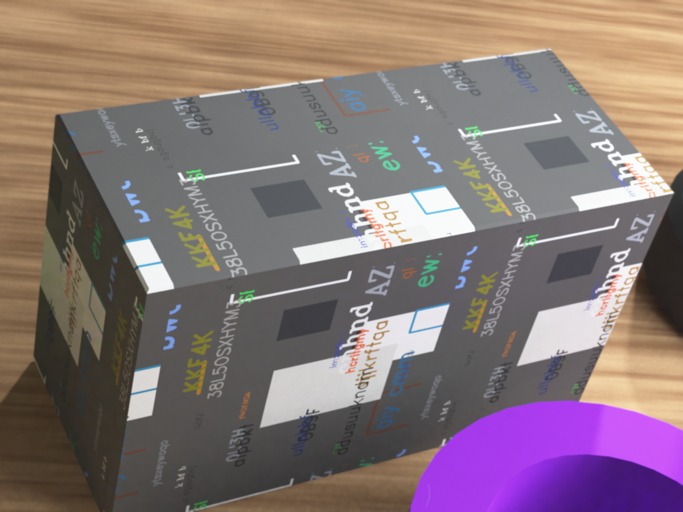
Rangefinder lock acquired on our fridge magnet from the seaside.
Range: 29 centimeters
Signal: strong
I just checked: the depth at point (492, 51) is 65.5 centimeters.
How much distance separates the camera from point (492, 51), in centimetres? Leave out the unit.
65.5
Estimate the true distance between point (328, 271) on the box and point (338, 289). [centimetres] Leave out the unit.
0.9
